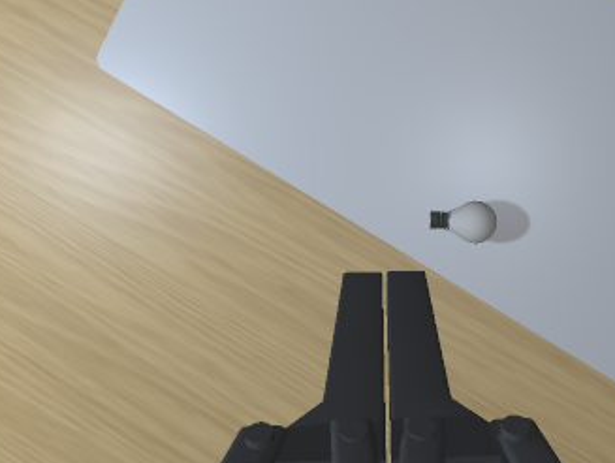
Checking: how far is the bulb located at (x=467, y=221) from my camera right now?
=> 40.3 cm
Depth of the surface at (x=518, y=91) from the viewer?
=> 40.9 cm
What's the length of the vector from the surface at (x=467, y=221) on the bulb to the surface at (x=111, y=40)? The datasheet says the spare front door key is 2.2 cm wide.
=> 25.5 cm
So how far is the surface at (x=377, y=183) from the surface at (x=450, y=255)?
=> 6.3 cm
